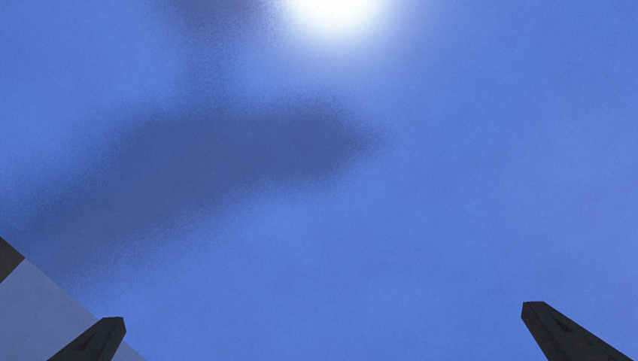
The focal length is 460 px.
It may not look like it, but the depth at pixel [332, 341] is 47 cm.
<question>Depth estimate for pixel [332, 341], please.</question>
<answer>According to the information above, 47 cm.</answer>
